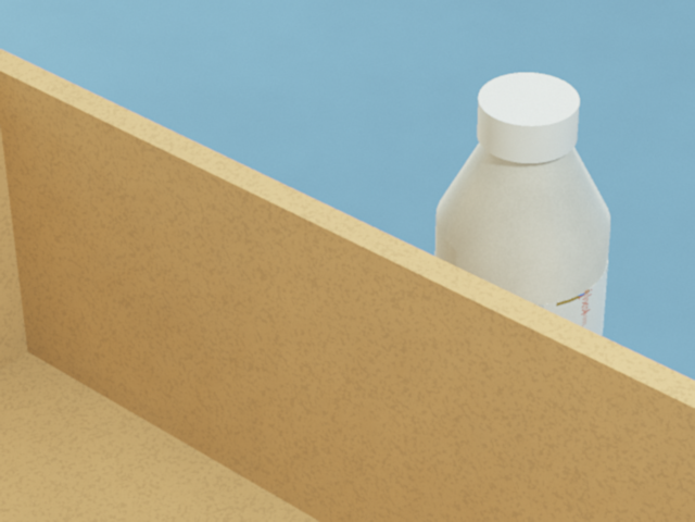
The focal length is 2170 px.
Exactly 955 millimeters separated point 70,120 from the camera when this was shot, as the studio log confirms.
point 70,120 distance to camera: 955 millimeters
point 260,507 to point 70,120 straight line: 193 millimeters
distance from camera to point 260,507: 978 millimeters
